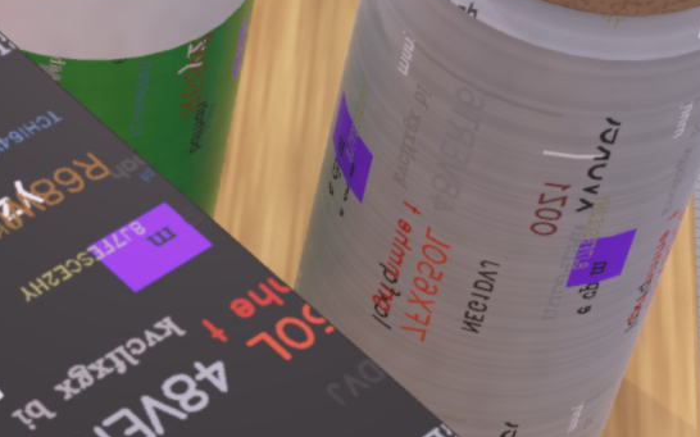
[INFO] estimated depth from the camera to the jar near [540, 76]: 383 millimetres
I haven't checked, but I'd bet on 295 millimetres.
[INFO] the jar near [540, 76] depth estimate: 383 millimetres
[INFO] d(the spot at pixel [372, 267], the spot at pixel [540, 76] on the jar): 60 millimetres
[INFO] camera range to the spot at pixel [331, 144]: 435 millimetres
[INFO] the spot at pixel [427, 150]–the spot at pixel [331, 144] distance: 35 millimetres
